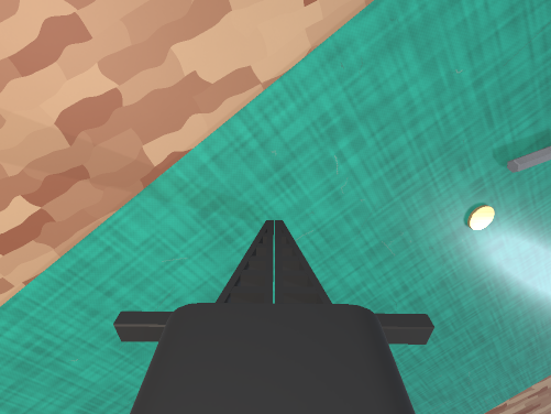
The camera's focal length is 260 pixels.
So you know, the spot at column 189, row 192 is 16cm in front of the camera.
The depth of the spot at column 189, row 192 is 16cm.
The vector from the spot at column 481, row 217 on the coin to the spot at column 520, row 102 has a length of 8.6cm.
